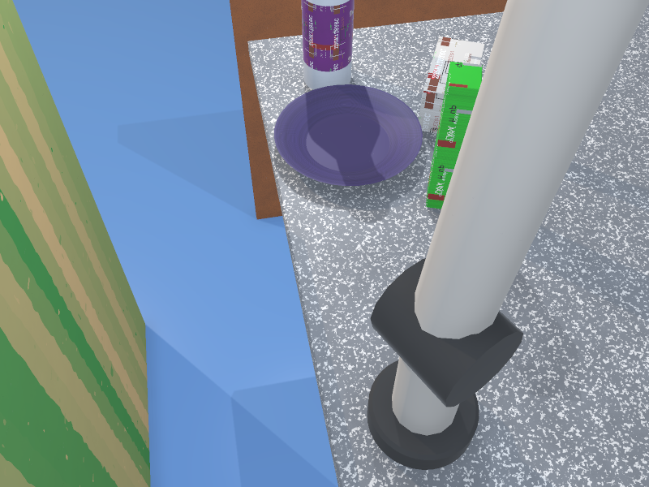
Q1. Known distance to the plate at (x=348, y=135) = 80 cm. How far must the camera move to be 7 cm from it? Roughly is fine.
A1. 73 cm

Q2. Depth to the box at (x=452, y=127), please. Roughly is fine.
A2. 64 cm

